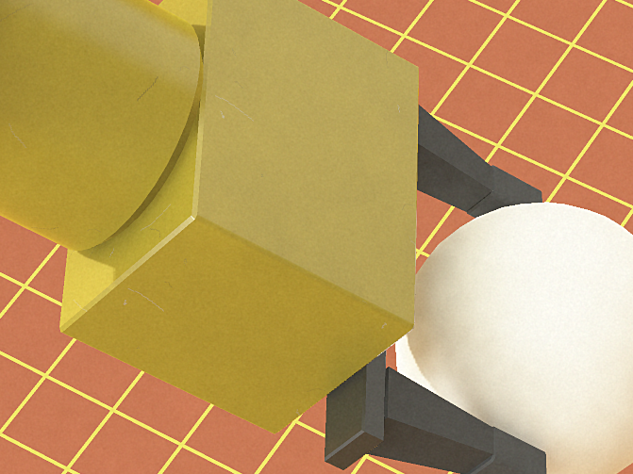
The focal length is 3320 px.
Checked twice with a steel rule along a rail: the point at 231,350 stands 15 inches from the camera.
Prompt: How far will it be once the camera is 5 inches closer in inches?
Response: 10 inches.

